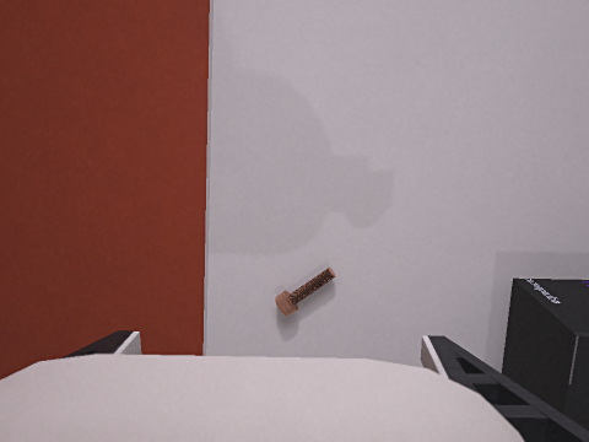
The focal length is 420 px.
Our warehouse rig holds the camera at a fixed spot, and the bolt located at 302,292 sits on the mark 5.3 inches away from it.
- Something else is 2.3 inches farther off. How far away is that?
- 7.6 inches
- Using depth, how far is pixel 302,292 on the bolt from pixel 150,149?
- 33.7 inches
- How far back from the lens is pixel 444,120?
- 4.8 inches
